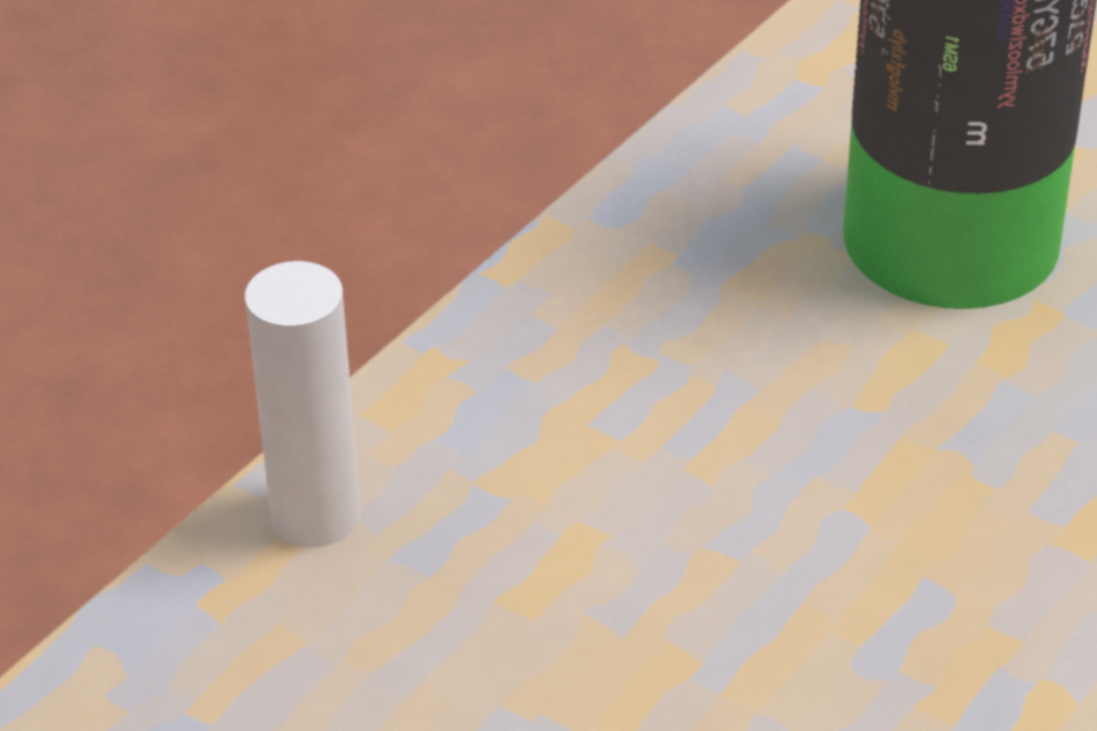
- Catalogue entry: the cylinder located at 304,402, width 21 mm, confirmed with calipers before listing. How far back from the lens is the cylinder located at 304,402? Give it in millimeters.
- approximately 631 mm
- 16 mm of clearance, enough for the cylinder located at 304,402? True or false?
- false
